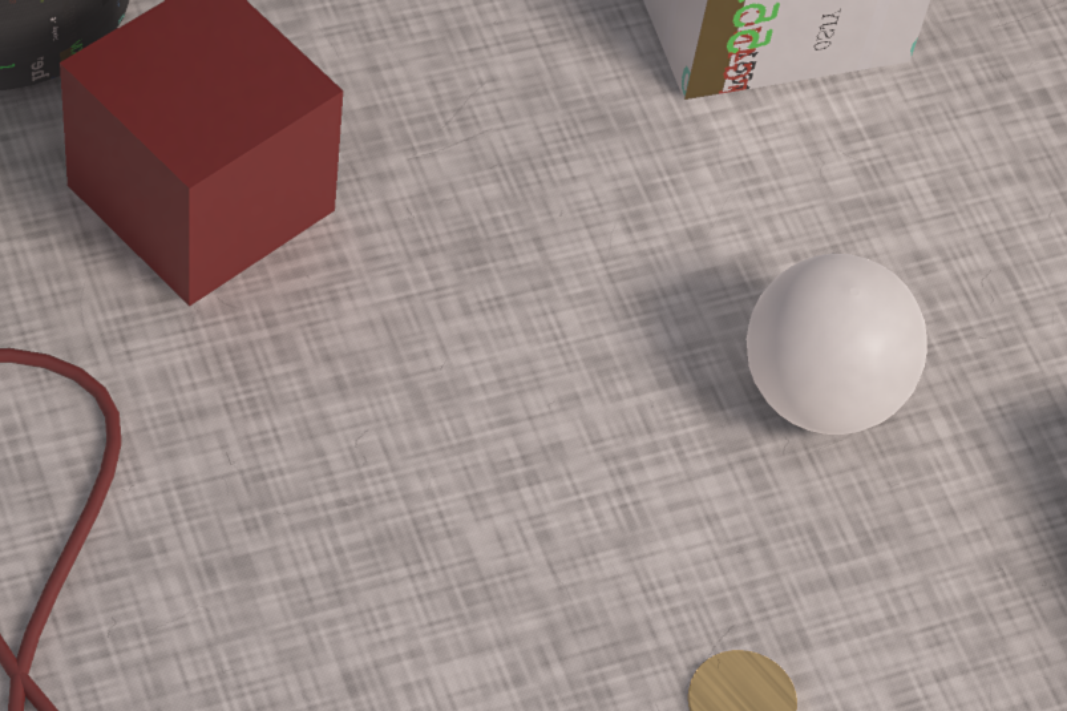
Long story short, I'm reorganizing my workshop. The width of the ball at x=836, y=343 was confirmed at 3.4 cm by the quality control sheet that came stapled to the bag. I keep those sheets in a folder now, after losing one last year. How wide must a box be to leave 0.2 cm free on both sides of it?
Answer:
3.8 cm
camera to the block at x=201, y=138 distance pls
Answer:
Approx. 52.6 cm
